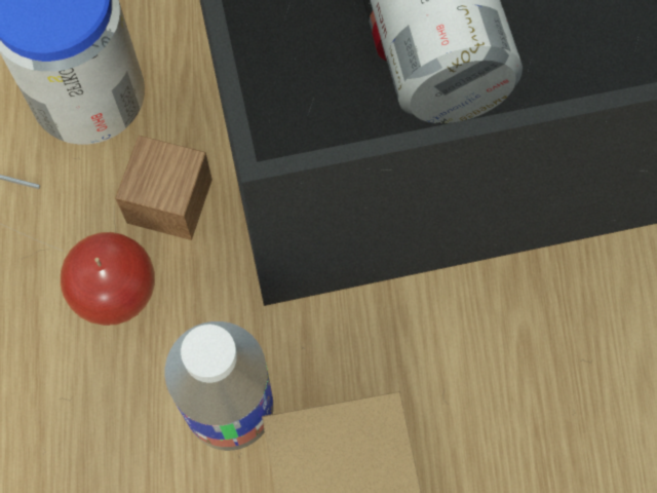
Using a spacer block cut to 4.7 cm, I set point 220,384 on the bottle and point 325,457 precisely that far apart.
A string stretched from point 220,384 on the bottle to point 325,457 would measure 4.7 cm.
